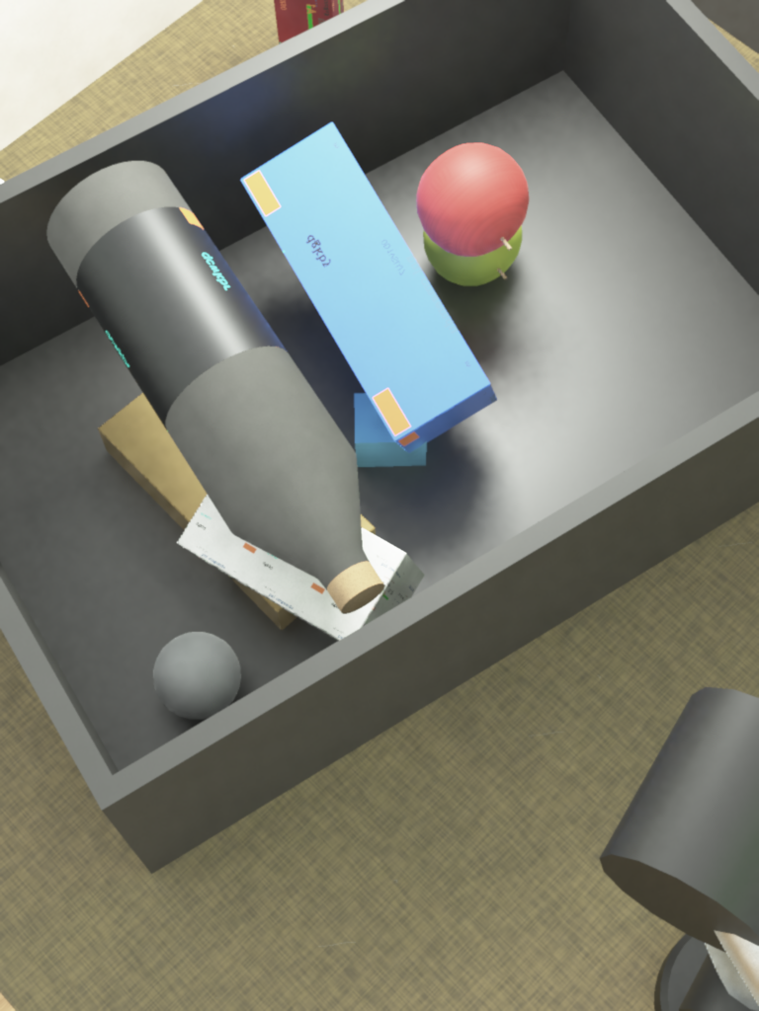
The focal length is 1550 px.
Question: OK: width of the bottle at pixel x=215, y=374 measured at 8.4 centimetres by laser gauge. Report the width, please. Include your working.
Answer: Physical size ≈ 8.4 cm (your figure)
Answer: 8.4 cm
